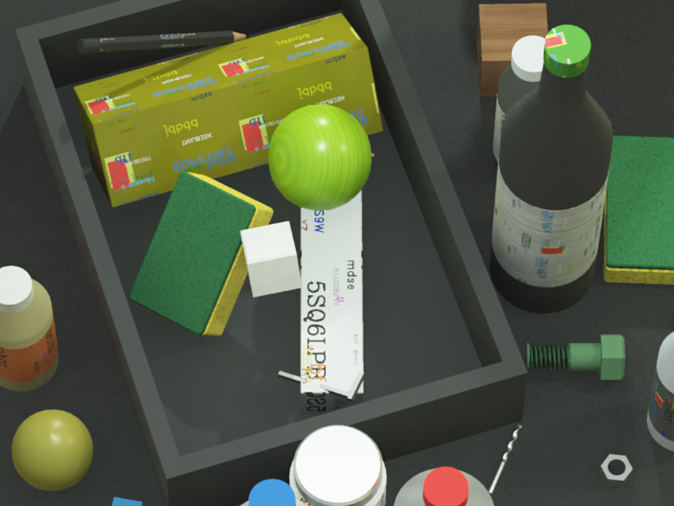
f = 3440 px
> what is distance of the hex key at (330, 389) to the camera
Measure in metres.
2.4
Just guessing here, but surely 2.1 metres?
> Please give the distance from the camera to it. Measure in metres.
2.4
